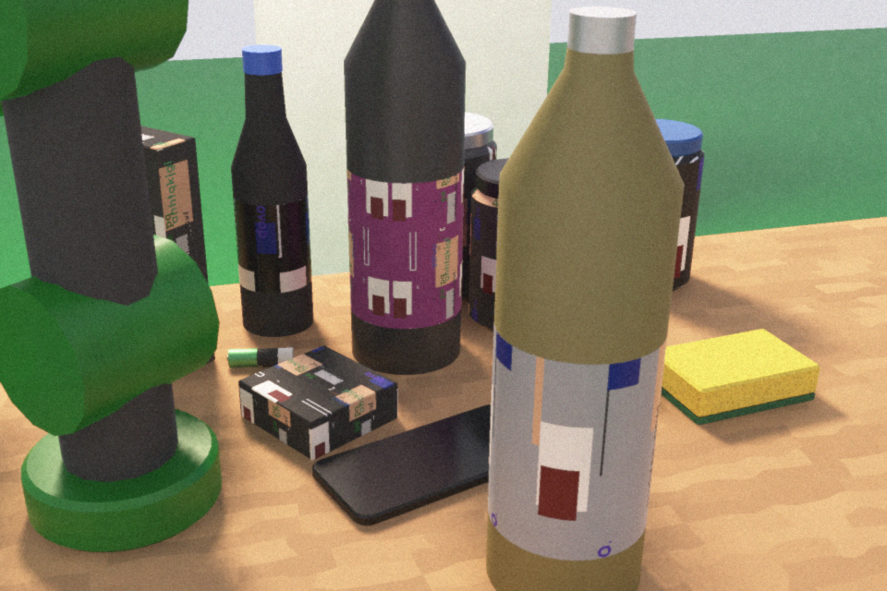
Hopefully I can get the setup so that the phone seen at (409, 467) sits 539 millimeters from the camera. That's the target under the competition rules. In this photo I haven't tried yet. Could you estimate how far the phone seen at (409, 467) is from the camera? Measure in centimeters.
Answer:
66.8 centimetres
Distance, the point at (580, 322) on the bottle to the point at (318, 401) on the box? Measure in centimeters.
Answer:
27.3 centimetres
